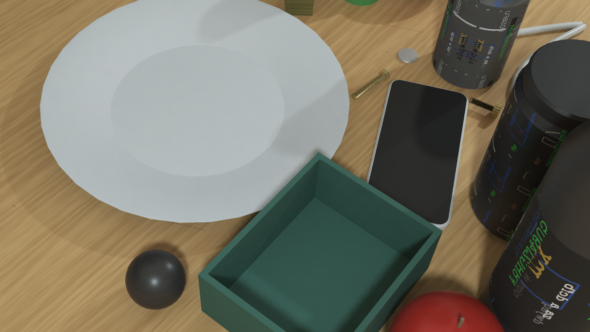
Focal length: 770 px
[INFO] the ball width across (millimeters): 42
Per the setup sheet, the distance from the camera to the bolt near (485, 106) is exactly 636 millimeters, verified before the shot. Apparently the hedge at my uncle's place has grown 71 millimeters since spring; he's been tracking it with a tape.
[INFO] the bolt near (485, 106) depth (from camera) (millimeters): 636
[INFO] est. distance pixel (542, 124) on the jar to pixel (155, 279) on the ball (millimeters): 261
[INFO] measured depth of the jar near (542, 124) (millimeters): 472
